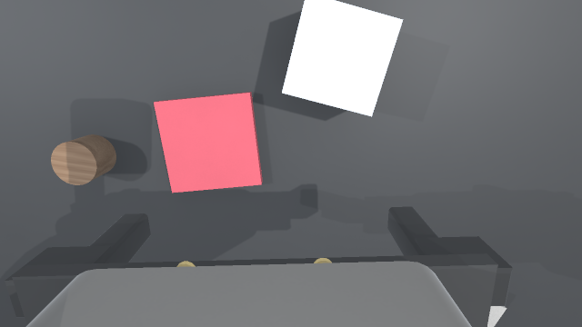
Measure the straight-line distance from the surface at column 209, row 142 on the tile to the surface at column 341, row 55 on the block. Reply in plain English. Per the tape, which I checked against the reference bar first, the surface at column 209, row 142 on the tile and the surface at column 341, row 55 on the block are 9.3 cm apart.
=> Between the surface at column 209, row 142 on the tile and the surface at column 341, row 55 on the block, the distance is 9.3 cm.
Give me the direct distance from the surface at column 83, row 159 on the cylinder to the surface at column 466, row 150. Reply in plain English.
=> From the surface at column 83, row 159 on the cylinder to the surface at column 466, row 150 it is 22.6 cm.
